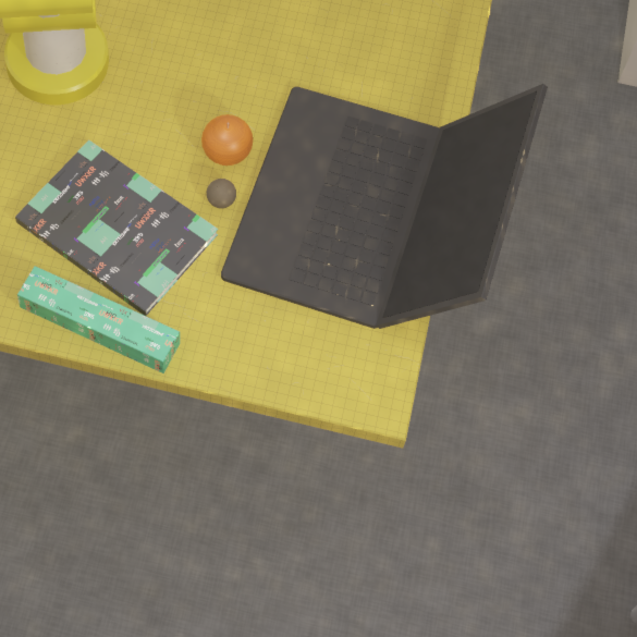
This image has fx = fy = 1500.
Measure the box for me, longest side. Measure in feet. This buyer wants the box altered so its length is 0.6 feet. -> 0.7
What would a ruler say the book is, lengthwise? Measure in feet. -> 0.7
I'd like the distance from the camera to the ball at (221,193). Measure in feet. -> 6.4
